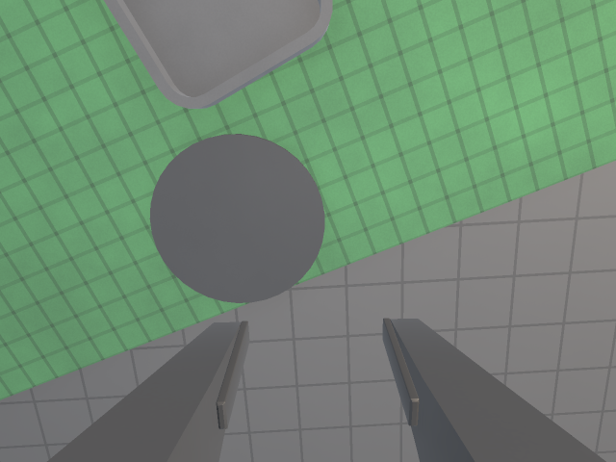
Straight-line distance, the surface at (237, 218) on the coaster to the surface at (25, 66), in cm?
12.5
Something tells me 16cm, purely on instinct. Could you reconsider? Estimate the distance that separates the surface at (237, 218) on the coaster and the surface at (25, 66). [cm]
12.5
